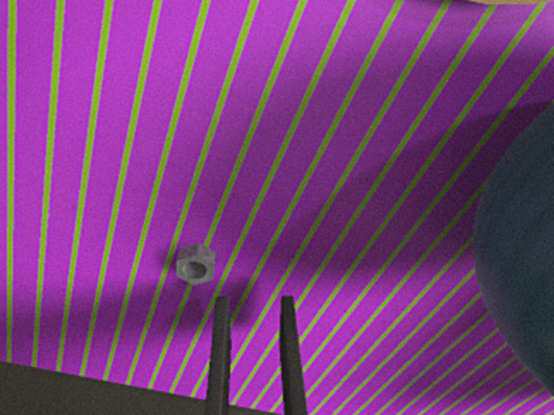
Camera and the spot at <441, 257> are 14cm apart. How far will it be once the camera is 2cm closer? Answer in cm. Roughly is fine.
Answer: 12
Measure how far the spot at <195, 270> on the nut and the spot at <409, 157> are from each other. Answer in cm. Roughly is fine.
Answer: 8
